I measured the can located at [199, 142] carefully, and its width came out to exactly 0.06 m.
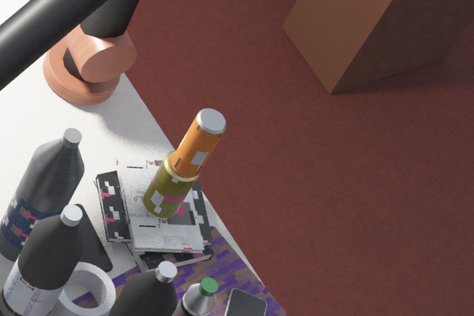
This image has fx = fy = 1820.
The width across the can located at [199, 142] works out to 0.06 m.
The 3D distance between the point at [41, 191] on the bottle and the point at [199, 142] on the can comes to 0.33 m.
